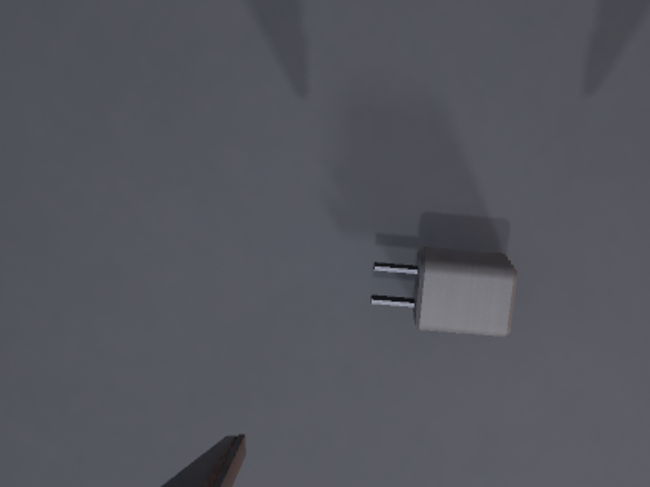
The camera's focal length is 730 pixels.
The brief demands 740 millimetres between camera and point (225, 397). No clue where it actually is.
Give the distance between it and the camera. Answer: Point (225, 397) sits about 300 millimetres away.
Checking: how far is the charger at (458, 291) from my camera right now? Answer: Somewhere near 253 millimetres.
